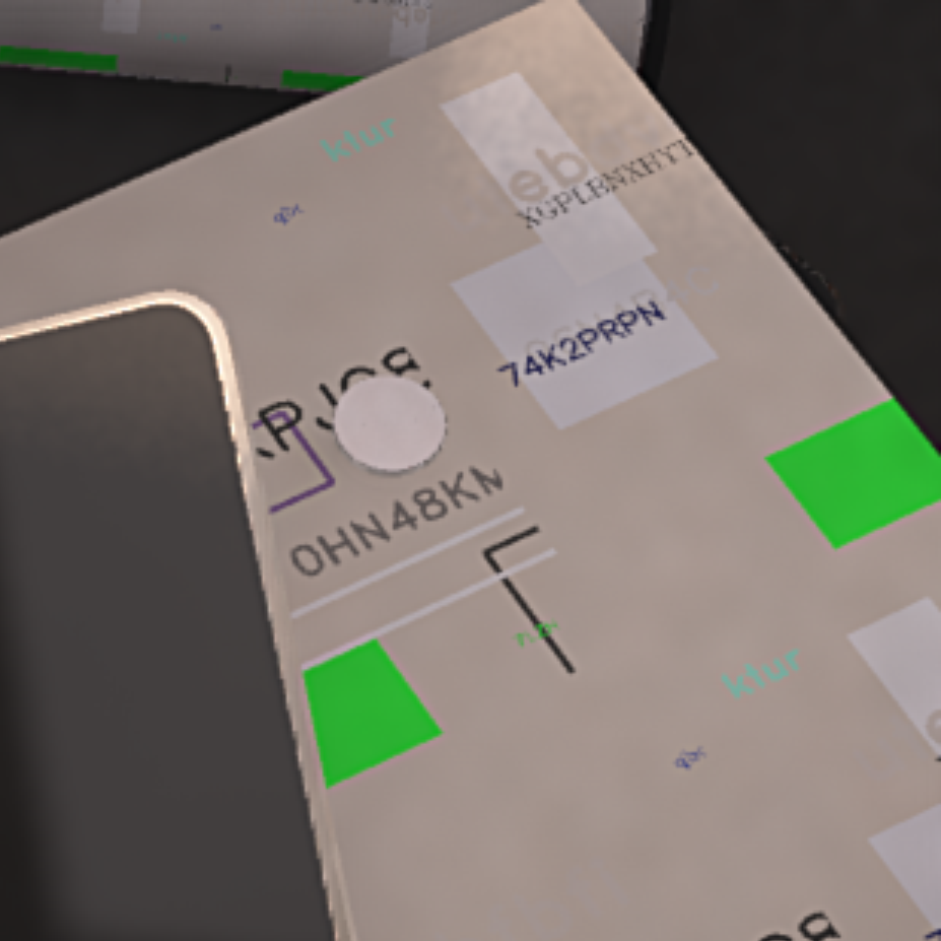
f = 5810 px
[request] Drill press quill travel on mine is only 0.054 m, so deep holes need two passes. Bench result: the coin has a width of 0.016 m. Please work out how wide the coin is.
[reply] 0.016 m wide.
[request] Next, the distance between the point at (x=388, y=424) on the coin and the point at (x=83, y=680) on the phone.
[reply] I get 0.082 m.
